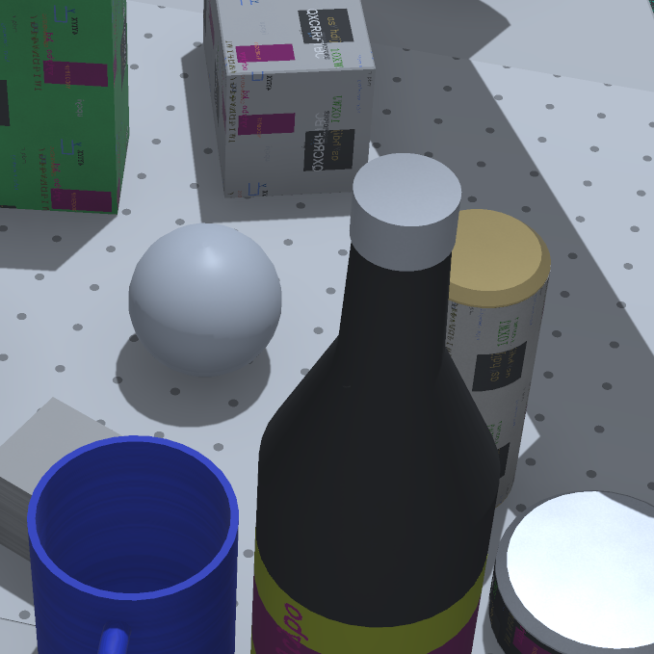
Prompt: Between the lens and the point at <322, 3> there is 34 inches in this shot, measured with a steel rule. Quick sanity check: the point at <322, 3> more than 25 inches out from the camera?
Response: Yep.

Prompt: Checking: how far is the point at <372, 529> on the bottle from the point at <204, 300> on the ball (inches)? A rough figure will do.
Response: 9 inches.

